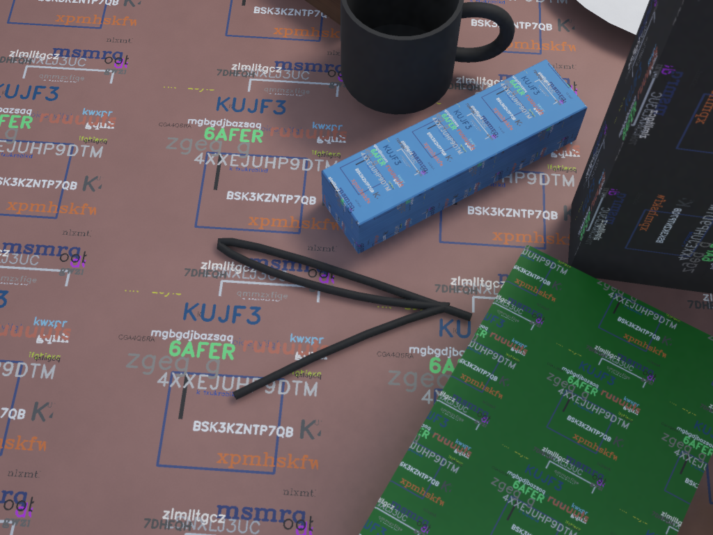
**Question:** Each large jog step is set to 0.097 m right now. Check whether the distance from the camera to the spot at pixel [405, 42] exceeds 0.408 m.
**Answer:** Yes

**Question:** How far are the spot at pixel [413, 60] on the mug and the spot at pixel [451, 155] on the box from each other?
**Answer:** 0.067 m

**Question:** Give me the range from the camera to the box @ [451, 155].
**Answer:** 0.637 m

